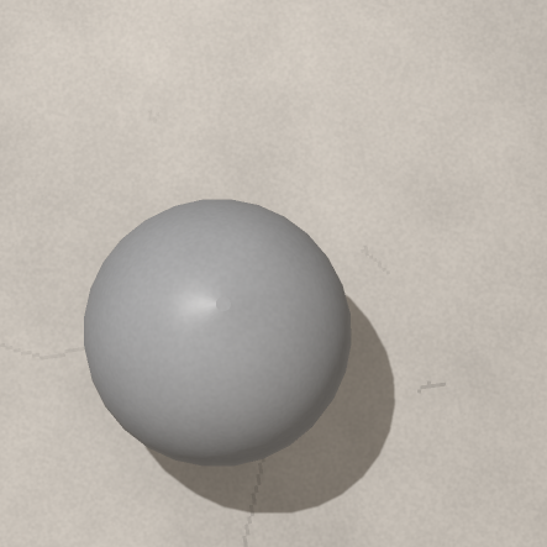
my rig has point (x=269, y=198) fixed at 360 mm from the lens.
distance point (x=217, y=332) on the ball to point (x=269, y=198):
69 mm
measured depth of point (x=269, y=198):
360 mm
